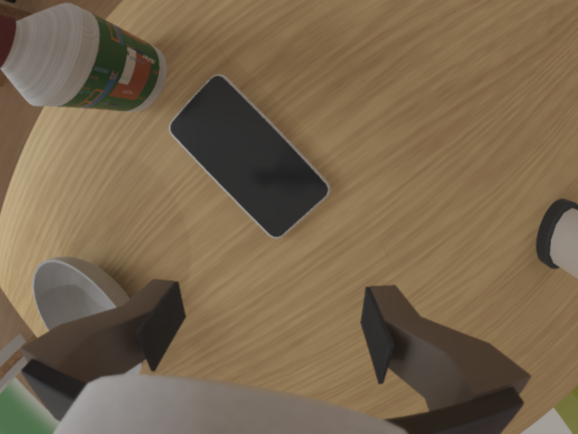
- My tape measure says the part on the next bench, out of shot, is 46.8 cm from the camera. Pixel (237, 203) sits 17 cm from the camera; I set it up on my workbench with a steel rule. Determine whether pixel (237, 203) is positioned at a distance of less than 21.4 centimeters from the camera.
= yes
